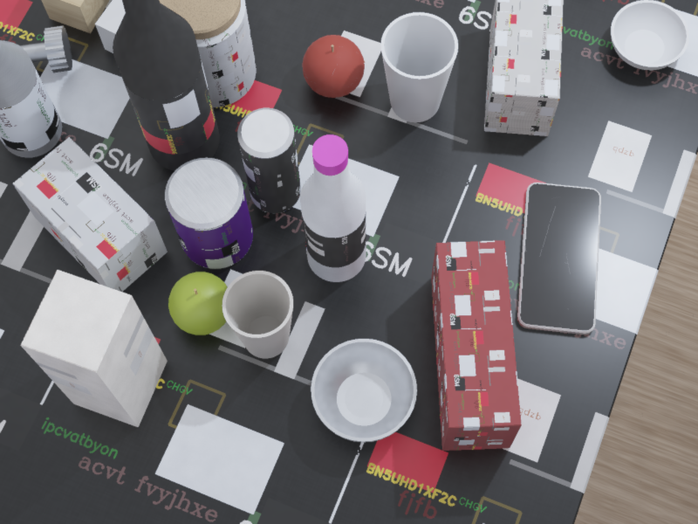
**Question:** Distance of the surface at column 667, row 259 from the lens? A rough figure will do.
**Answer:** approximately 206 cm

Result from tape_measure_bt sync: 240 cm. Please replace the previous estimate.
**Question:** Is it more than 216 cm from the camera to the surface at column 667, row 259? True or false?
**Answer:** true

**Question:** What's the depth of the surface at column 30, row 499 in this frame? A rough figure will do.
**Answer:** approximately 129 cm

